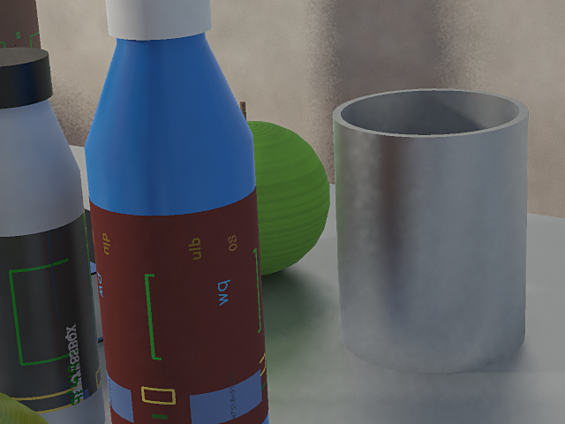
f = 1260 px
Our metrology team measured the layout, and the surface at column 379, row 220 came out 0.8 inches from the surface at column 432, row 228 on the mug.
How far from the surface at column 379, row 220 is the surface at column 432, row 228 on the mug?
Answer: 0.8 inches
